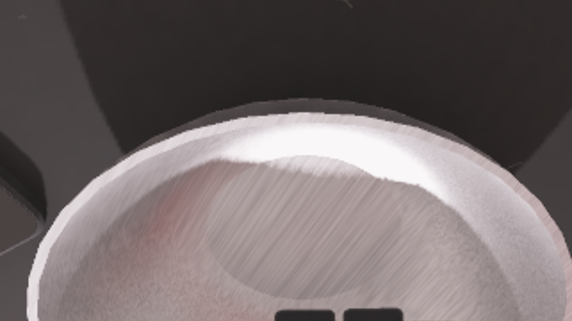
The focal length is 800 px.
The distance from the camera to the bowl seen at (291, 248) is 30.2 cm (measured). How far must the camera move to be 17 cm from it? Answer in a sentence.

That would be 13.2 cm.

